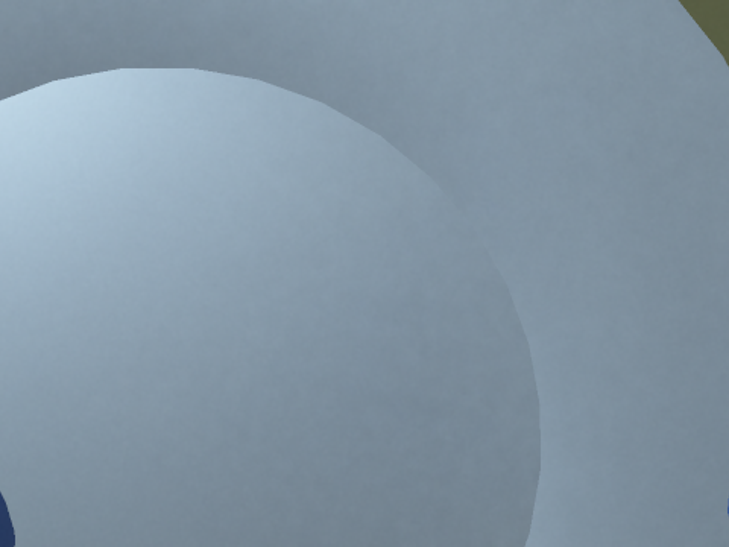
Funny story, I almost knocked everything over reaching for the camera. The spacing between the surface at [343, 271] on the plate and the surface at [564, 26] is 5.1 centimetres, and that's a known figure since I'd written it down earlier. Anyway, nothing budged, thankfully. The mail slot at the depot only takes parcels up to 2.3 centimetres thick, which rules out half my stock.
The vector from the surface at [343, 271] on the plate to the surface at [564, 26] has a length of 5.1 centimetres.
